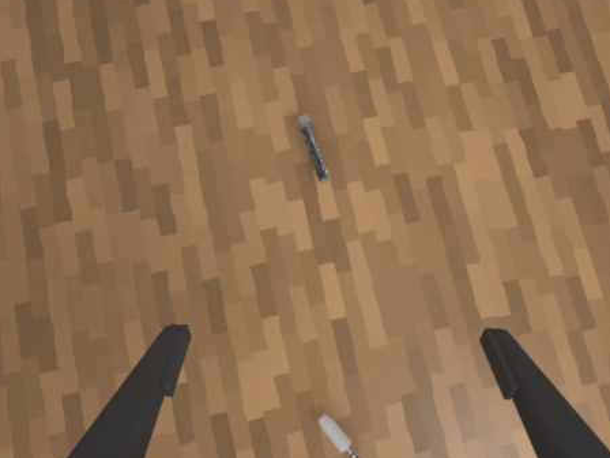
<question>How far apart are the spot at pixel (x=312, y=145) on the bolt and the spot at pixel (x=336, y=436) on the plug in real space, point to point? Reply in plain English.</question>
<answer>Measured in 3D, the distance from the spot at pixel (x=312, y=145) on the bolt to the spot at pixel (x=336, y=436) on the plug is 19.2 cm.</answer>
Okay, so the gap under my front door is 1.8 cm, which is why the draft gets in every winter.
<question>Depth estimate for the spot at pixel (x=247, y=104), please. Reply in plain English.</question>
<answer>The distance from the camera to the spot at pixel (x=247, y=104) is 27.8 cm.</answer>
